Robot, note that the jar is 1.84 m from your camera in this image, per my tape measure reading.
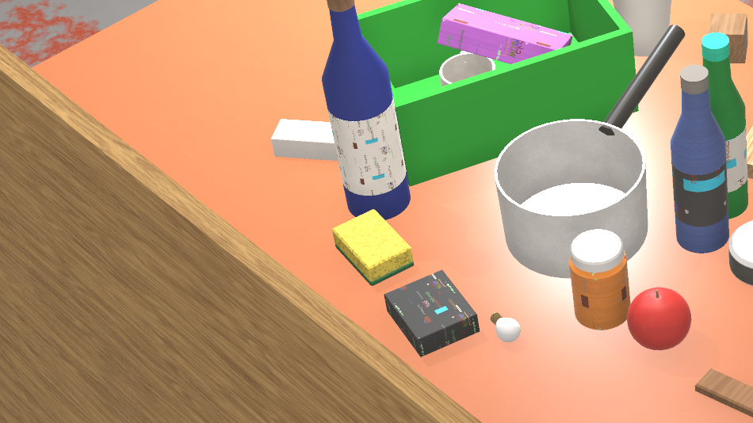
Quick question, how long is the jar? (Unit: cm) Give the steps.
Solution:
Depth = 184.0 cm (given)
Endpoints: (595, 230), (604, 329)
Size in the image = √((604 − 595)² + (329 − 230)²) = 99 px
Focal length ≈ 2050 px
True size = depth × size in the image ÷ focal length = 184.0 × 99 ÷ 2050 = 8.9 cm
